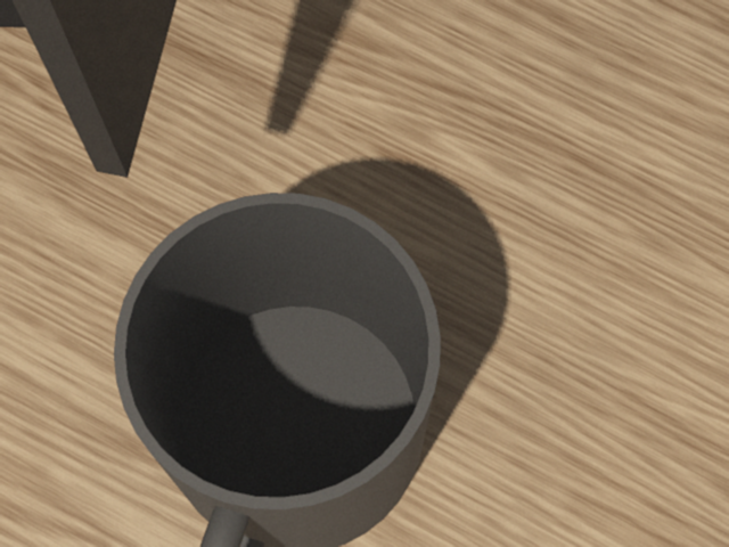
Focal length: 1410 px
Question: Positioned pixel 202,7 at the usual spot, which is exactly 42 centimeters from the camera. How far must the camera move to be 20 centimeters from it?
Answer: 22 centimeters

